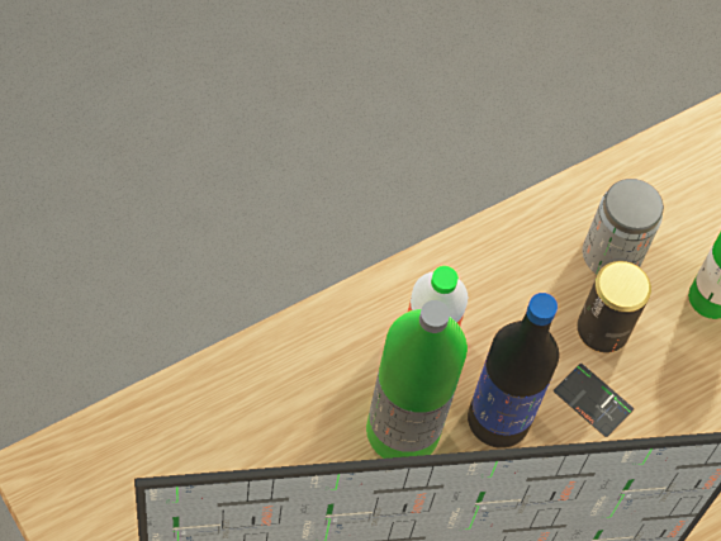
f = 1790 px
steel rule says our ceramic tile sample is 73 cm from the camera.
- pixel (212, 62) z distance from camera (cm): 329
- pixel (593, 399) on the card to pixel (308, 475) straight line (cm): 64
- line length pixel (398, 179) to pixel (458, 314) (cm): 117
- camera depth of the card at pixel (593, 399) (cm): 215
